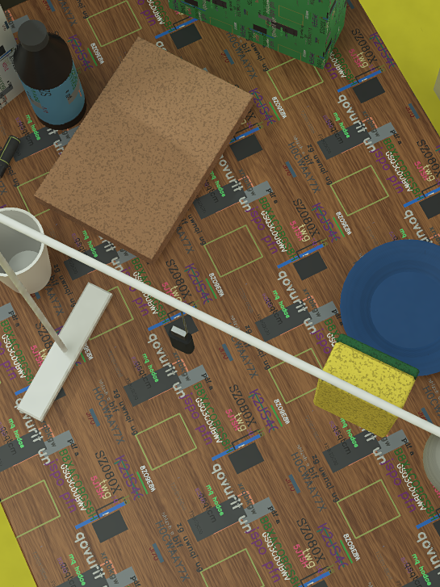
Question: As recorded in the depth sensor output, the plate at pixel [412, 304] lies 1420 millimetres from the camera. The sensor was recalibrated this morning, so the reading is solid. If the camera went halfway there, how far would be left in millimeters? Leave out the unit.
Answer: 710

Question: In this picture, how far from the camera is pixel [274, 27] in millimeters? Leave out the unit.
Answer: 1470

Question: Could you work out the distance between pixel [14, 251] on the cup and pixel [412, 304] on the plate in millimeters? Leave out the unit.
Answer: 491

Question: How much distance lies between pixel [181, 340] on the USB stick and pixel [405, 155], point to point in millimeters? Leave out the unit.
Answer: 606

